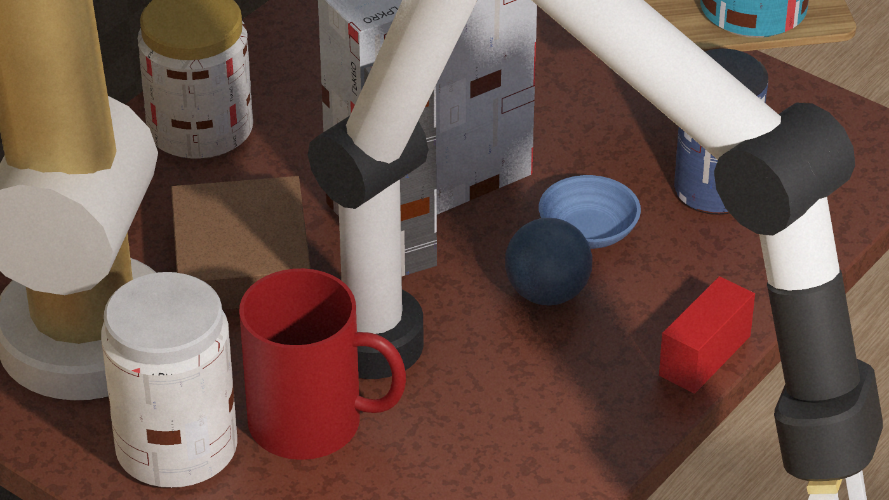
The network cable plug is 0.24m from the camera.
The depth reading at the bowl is 2m.
